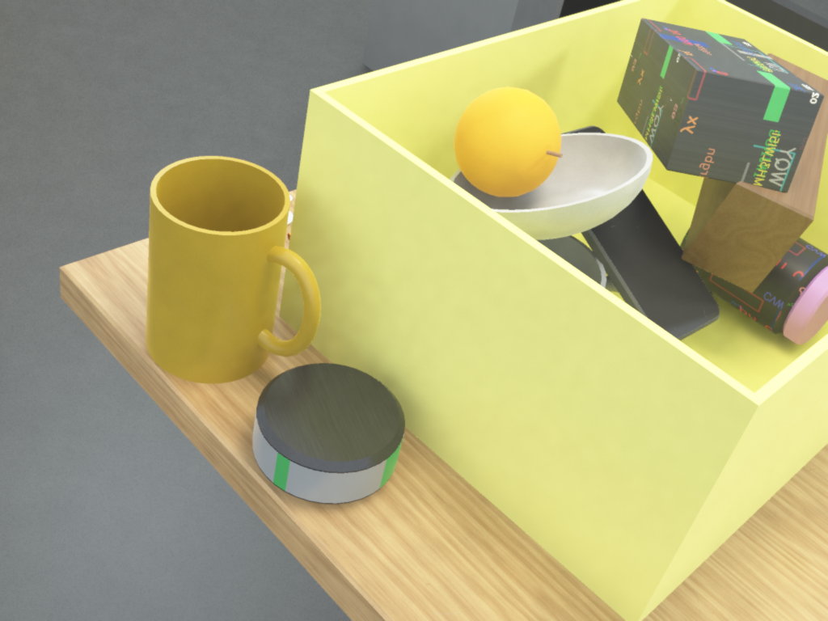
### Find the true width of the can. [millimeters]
82 millimeters

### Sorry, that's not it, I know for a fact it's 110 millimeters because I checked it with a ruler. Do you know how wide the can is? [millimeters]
110 millimeters

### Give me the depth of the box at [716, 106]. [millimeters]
829 millimeters

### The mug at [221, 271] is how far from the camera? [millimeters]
784 millimeters

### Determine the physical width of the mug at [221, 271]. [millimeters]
131 millimeters

